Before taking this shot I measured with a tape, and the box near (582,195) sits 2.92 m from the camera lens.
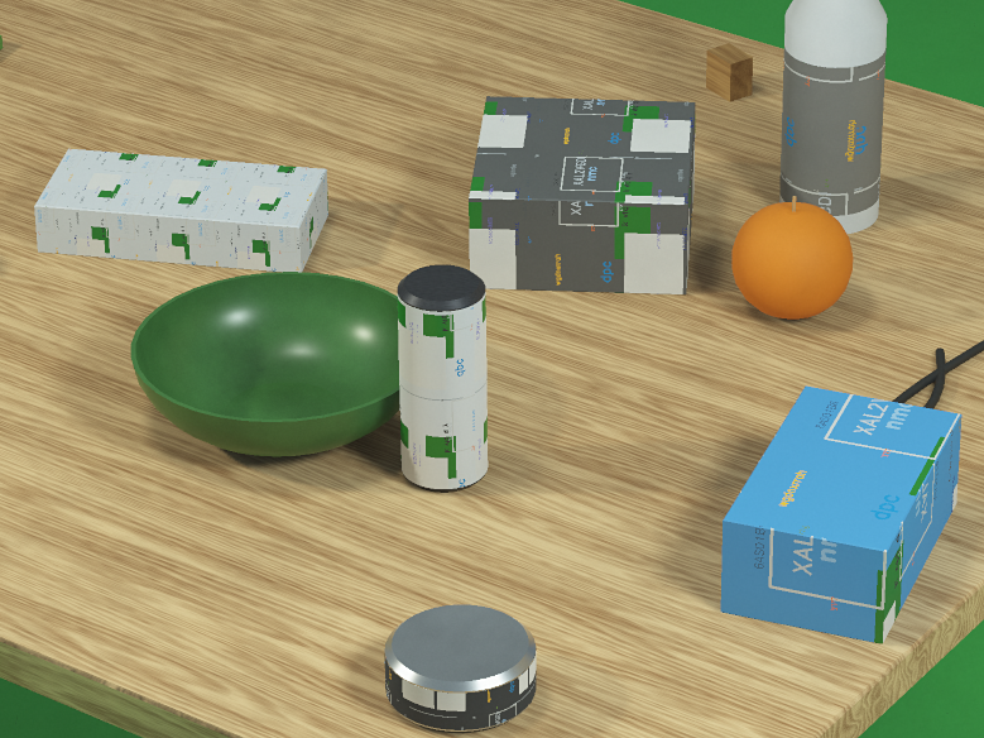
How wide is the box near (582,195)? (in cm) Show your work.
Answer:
Distance = 292.0 cm (as stated)
Edge pixels: (470, 192), (692, 198)
Size in the image = sqrt((692 - 470)^2 + (198 - 192)^2) = 222 px
Focal length ≈ 4080 px
Actual size = distance * size in the image / focal length = 292.0 * 222 / 4080 = 15.9 cm
